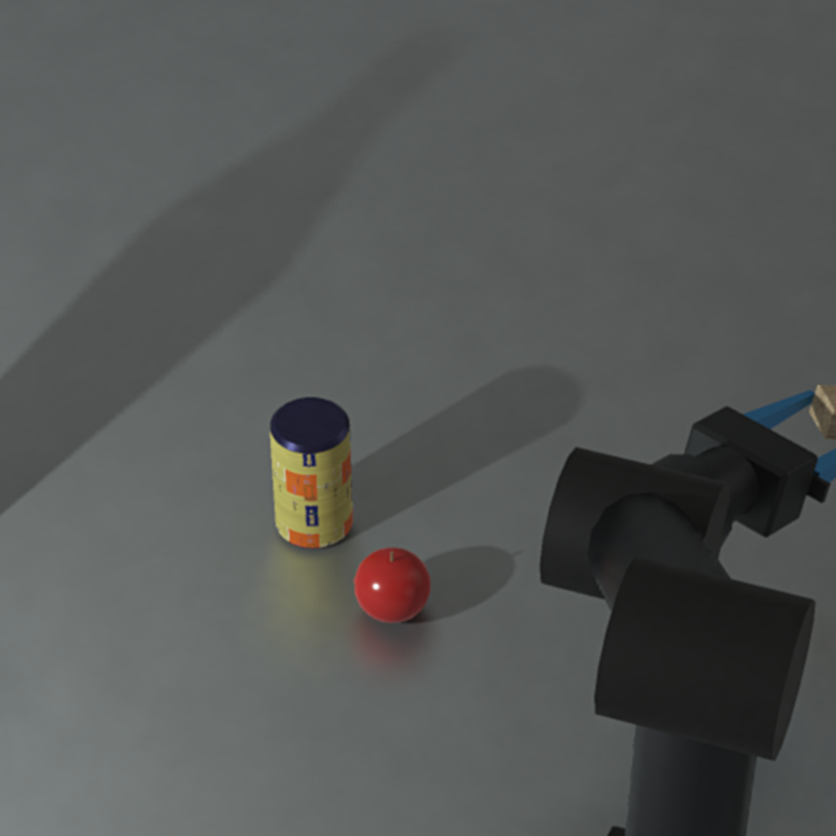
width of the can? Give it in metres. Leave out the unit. 0.06
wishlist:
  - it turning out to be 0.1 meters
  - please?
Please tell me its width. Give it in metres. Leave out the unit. 0.06
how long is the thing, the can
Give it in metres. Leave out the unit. 0.13
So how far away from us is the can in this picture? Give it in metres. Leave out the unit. 2.26
